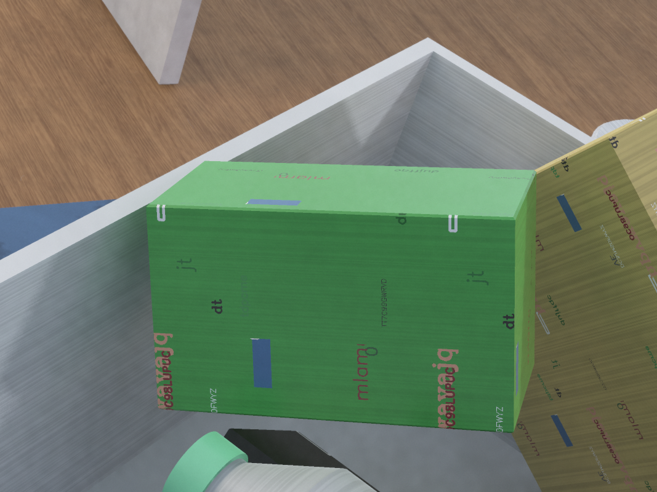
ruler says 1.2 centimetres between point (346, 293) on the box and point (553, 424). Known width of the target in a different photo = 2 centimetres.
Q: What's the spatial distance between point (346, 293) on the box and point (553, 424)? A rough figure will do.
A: About 16 centimetres, going by the photo. Is 1.2 centimetres a typo?
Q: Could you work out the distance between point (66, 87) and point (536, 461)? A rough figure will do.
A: 154 centimetres
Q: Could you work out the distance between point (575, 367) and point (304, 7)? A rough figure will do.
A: 193 centimetres
